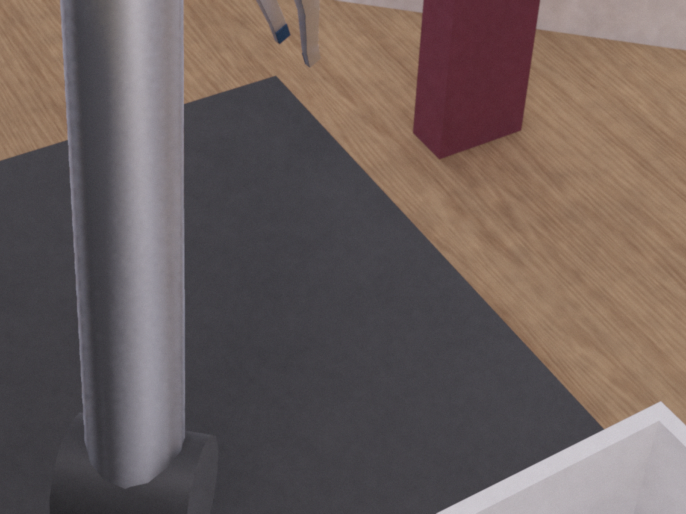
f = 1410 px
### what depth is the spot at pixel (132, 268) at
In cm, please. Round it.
76

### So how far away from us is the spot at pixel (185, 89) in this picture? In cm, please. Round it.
293

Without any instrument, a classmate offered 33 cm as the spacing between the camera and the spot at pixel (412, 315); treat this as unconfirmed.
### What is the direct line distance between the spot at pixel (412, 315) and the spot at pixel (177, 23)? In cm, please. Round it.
59

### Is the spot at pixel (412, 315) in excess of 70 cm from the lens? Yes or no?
Yes.

